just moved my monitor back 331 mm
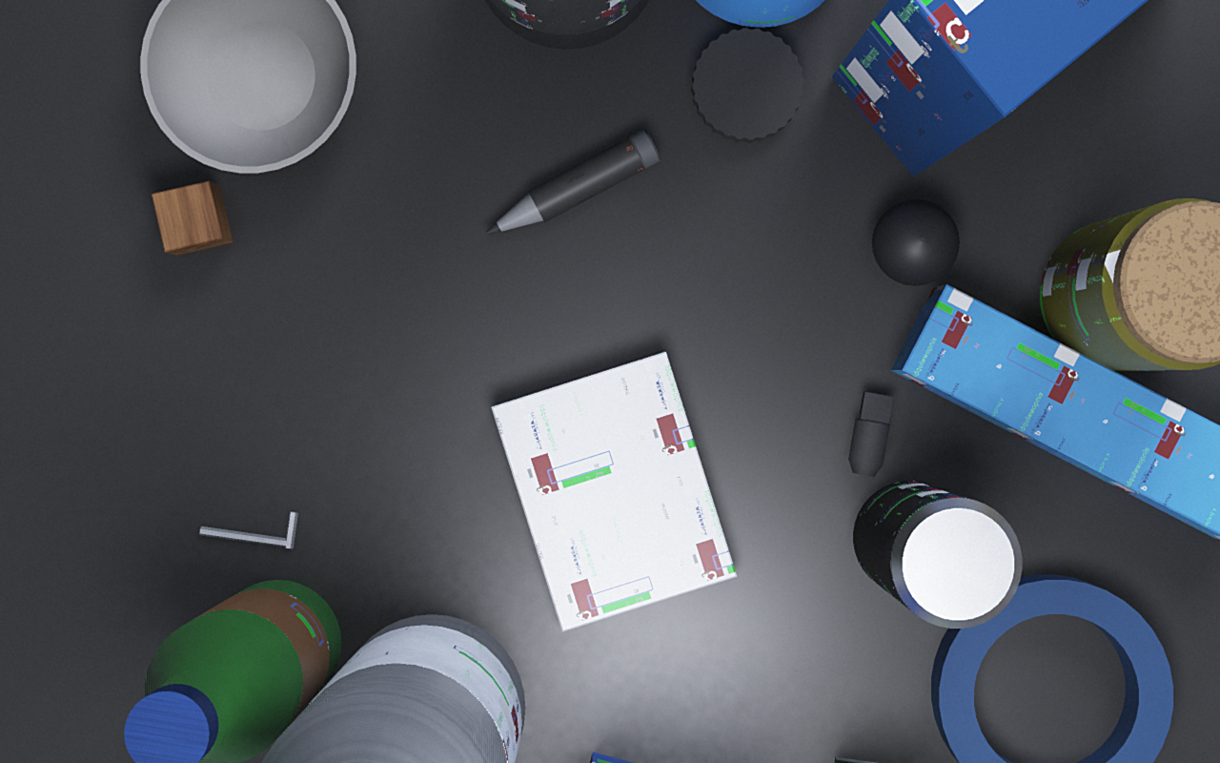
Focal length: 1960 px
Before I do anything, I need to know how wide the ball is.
About 39 mm
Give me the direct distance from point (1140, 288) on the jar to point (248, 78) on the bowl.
About 418 mm
